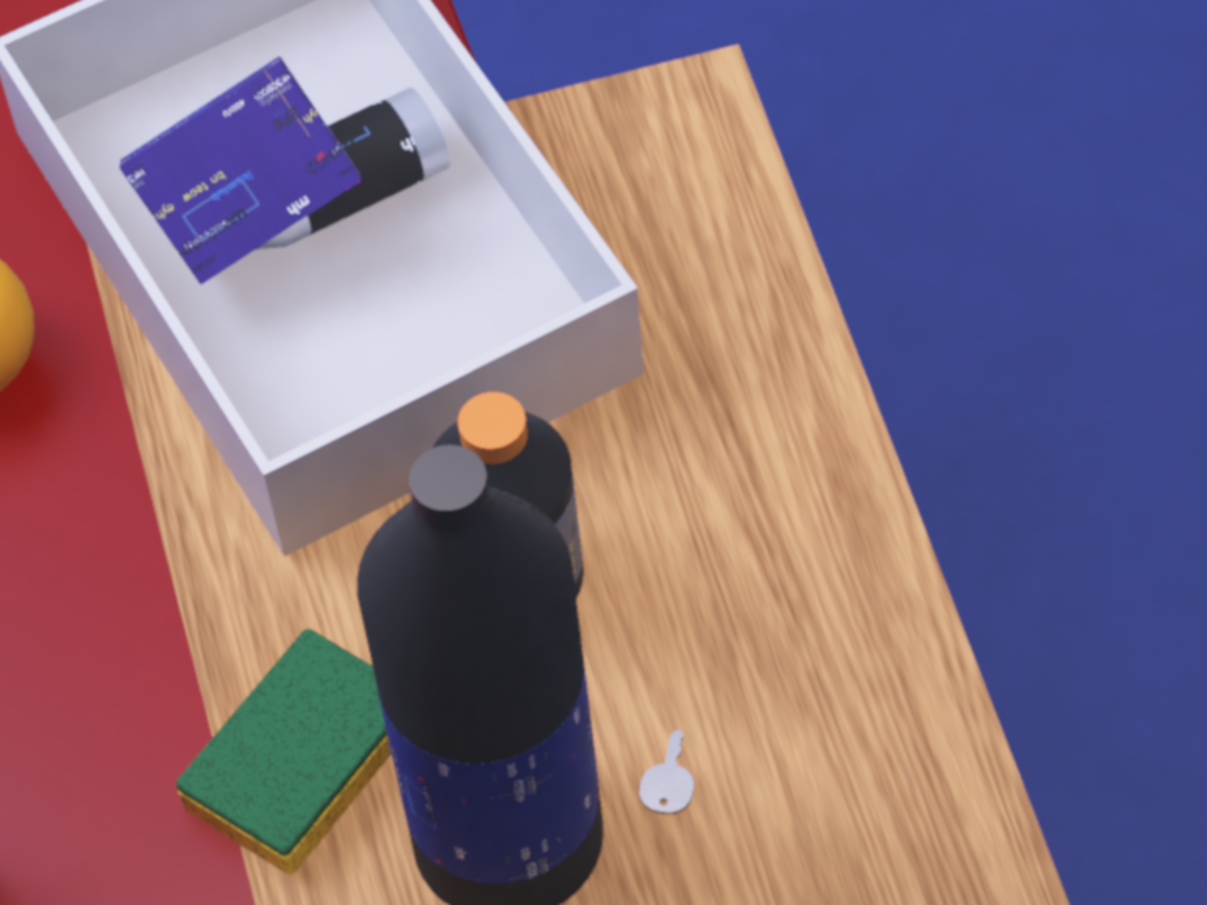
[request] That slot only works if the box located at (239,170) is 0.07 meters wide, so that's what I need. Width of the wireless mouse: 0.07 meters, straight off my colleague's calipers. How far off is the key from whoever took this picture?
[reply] 1.71 meters.
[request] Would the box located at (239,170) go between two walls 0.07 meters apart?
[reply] No.
